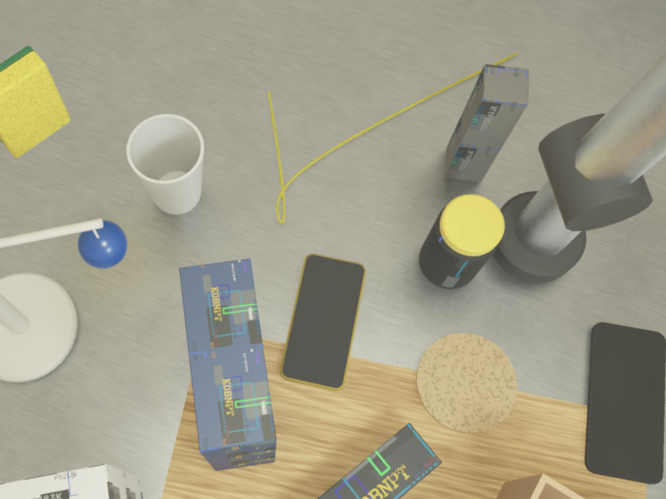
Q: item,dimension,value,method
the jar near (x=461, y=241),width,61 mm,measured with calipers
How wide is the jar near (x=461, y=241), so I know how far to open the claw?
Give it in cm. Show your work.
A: Physical size = 6.1 cm (from the question)
Answer: 6.1 cm
